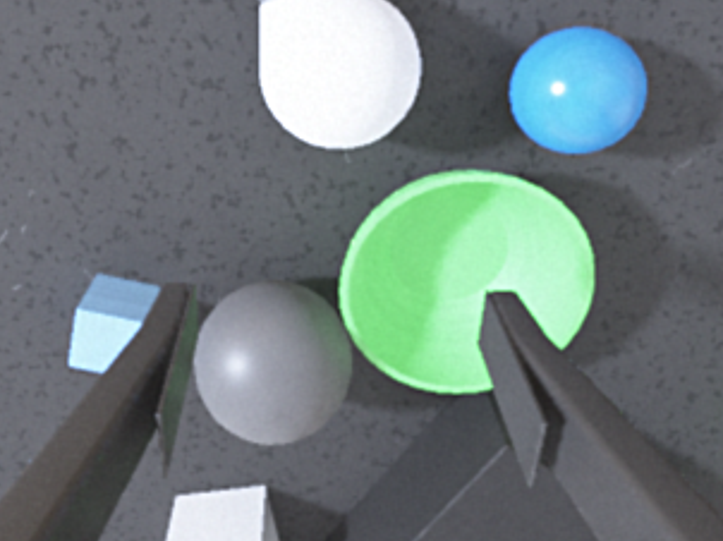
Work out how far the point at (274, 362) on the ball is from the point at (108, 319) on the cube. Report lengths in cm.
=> That's roughly 7.8 centimeters.
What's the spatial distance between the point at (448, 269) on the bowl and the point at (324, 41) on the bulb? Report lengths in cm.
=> About 13.5 centimeters apart.
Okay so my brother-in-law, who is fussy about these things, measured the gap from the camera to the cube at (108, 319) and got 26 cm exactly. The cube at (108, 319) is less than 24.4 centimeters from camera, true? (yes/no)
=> No
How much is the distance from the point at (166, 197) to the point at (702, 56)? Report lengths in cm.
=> Straight line: 21.4 centimeters.
